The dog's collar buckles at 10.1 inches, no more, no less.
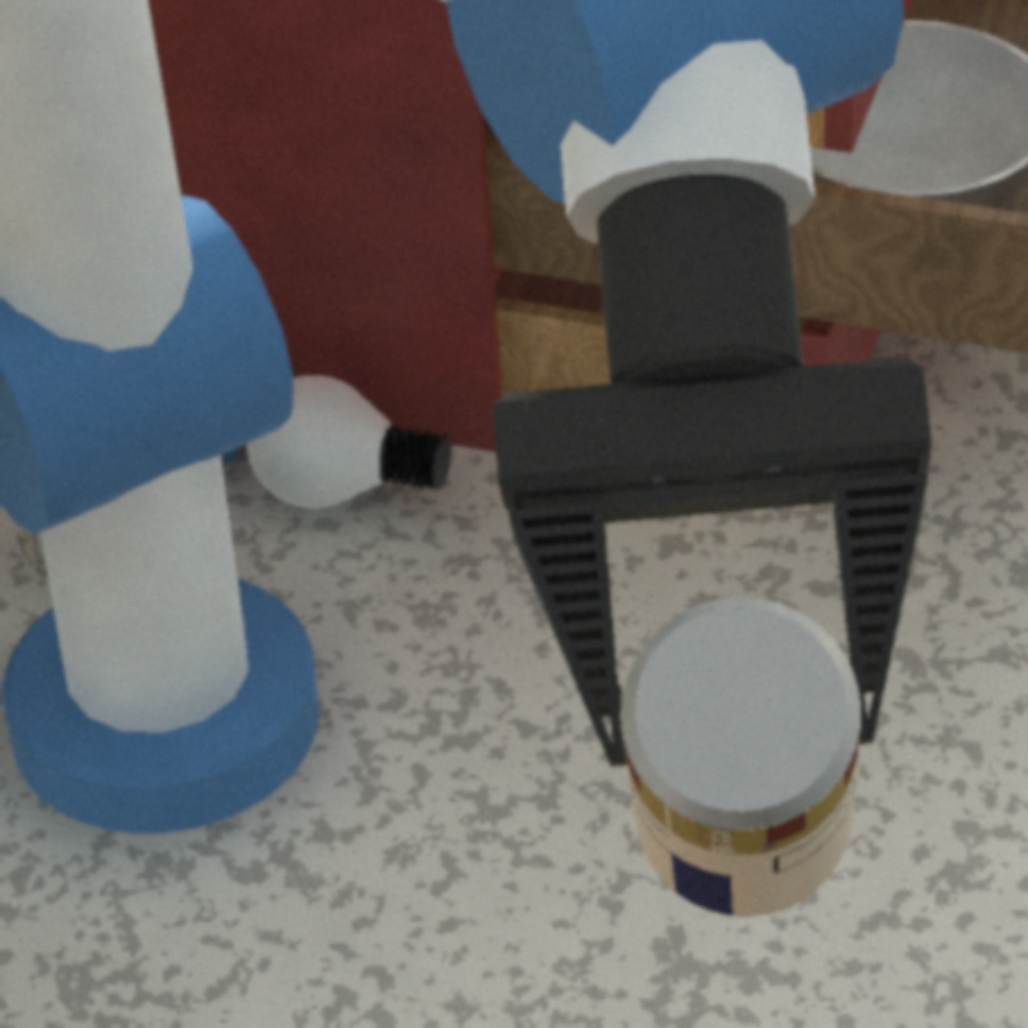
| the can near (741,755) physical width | 2.5 inches. |
